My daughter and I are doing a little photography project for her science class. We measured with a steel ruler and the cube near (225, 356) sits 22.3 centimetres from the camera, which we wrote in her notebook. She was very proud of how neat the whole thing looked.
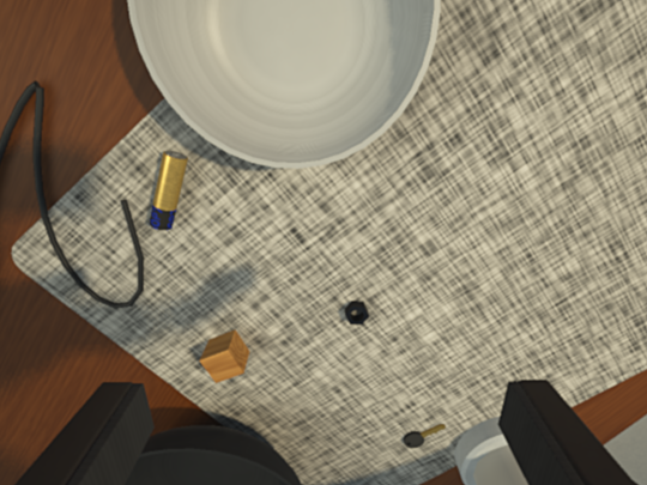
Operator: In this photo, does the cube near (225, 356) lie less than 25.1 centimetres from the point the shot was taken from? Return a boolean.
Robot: True
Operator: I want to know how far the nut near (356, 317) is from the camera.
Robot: About 23.2 centimetres.
